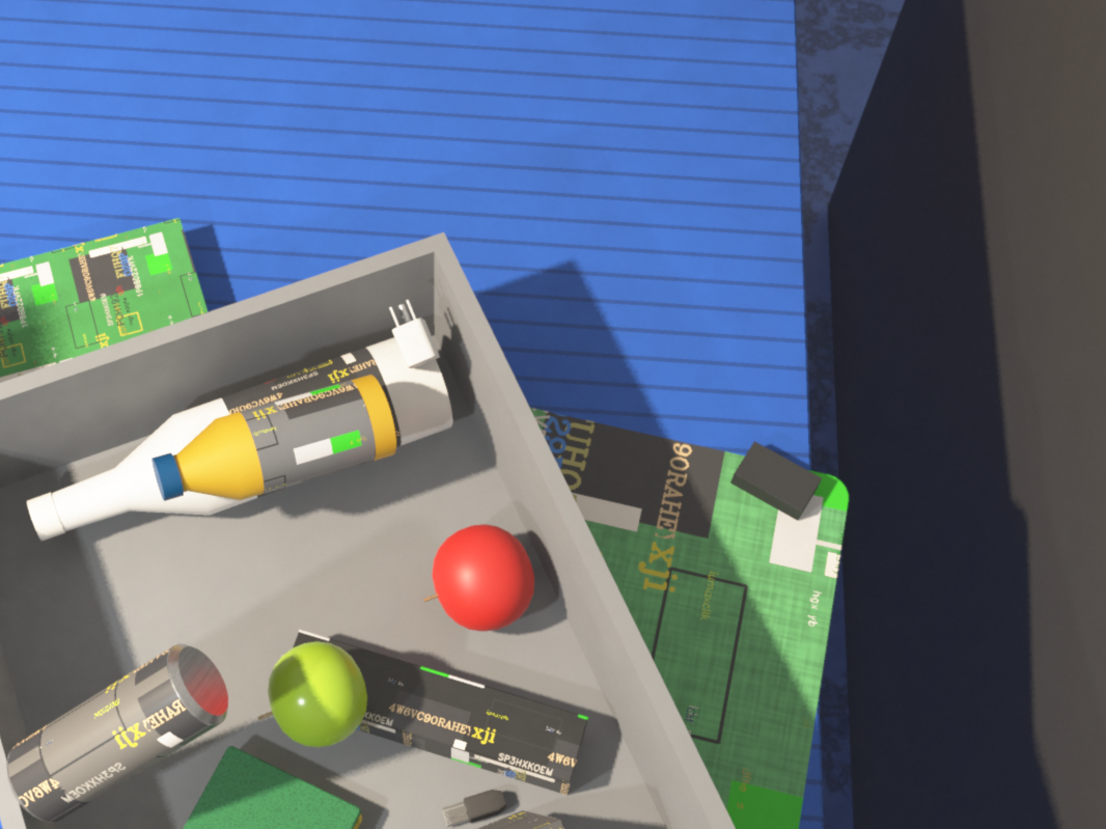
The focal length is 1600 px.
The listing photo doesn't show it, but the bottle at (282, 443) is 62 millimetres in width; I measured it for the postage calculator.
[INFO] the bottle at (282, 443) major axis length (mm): 176
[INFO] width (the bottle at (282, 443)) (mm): 62
